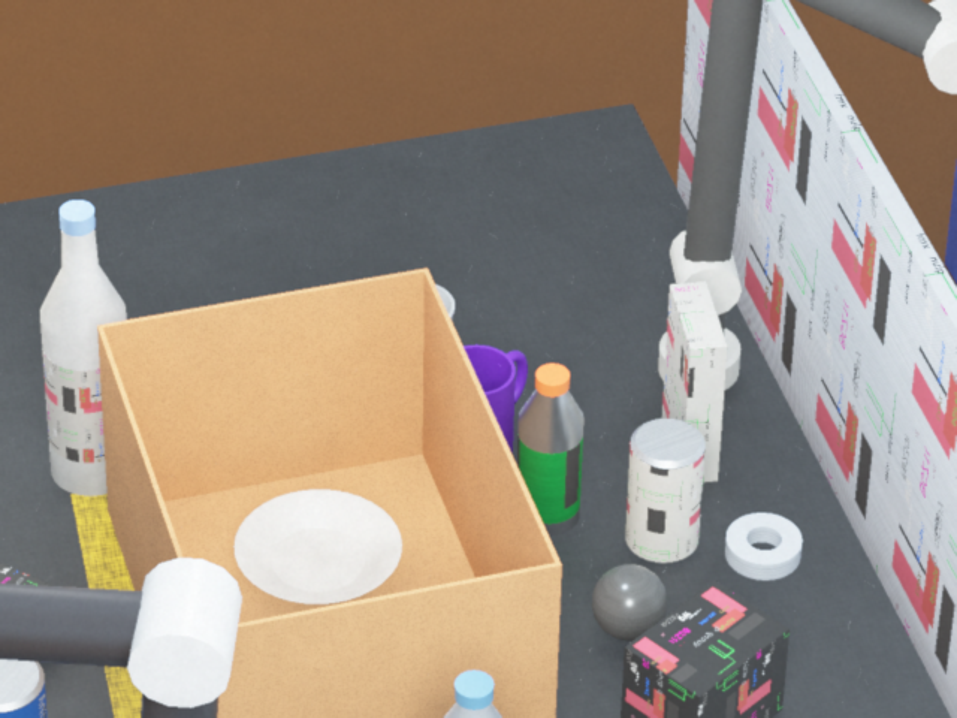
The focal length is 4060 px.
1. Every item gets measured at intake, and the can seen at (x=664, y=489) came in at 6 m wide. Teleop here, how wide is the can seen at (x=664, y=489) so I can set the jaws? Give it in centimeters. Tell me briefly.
It looks closer to 6cm, so I'd double-check that 6 m.
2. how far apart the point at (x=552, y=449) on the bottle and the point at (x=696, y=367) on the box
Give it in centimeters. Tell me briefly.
Somewhere around 15cm.
